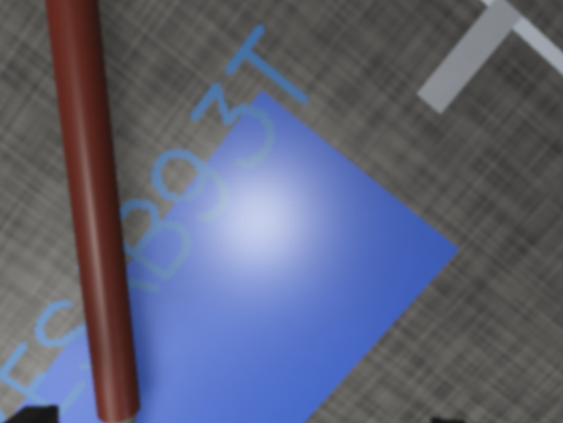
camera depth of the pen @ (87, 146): 10.2 centimetres.
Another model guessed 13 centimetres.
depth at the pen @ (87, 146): 10.2 centimetres.
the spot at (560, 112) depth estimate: 10.9 centimetres.
